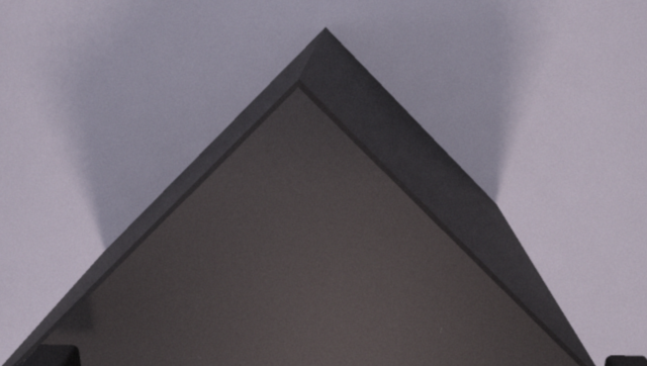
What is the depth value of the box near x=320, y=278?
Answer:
Looks like 10.5 cm.
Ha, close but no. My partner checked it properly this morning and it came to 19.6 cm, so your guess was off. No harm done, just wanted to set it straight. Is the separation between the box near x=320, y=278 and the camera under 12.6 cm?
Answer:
No
